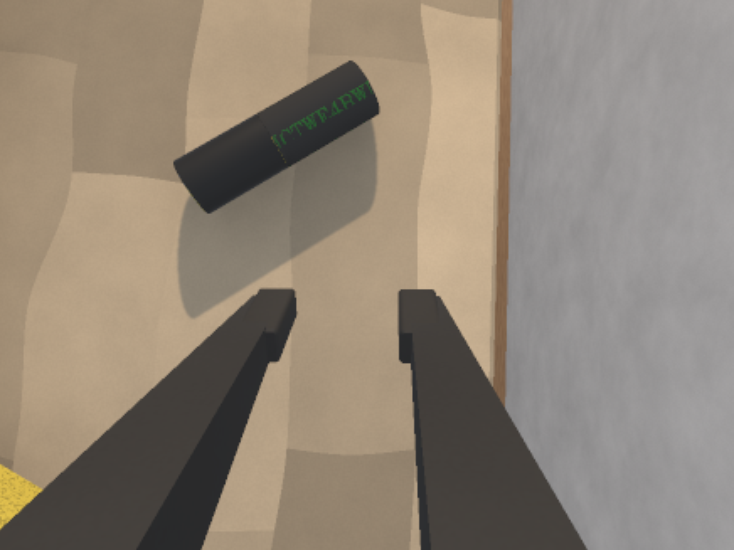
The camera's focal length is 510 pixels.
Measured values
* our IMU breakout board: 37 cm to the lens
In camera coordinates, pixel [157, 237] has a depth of 18 cm.
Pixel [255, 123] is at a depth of 17 cm.
